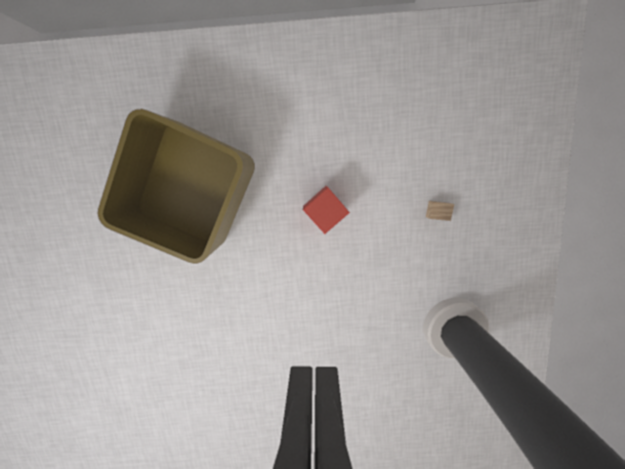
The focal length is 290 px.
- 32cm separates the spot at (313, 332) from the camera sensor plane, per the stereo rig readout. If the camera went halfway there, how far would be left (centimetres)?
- 16cm
